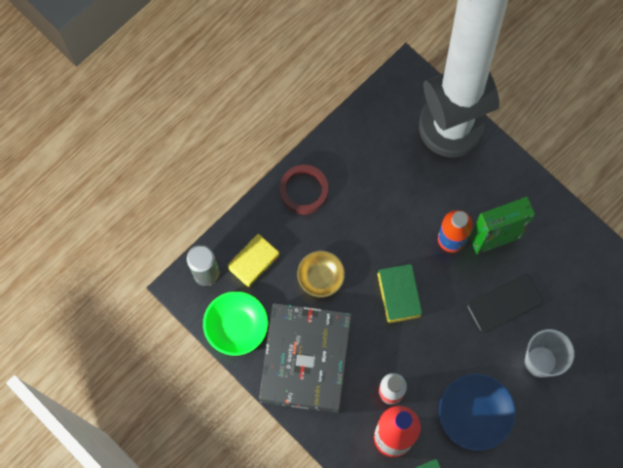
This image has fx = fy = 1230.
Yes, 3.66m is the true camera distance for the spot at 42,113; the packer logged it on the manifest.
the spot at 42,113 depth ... 3.66m
